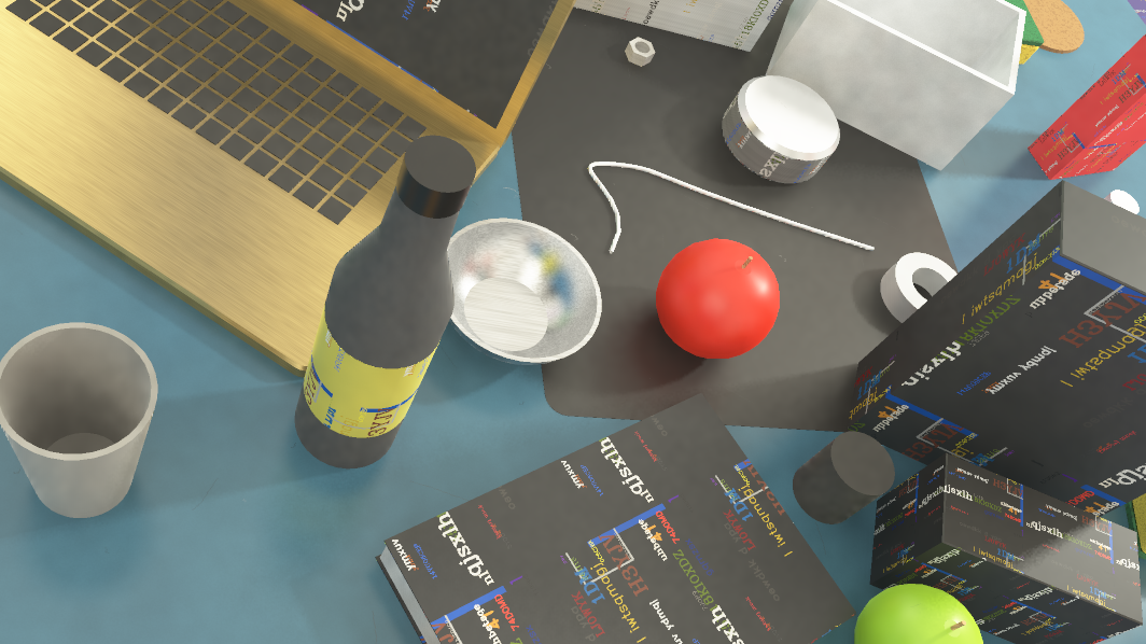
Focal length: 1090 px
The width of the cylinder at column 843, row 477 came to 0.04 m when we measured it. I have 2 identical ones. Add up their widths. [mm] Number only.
80
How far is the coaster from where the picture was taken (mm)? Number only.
1020
